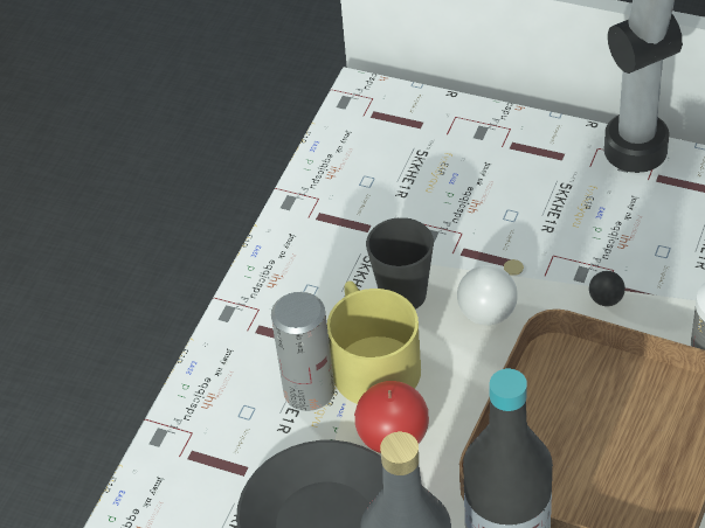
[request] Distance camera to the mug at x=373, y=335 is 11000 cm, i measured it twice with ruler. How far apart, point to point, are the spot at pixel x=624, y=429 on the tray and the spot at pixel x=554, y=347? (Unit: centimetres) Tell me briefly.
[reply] Roughly 12 cm.
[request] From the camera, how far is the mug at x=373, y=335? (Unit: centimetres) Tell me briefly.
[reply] About 181 cm, going by the photo. Is 11000 cm a typo?
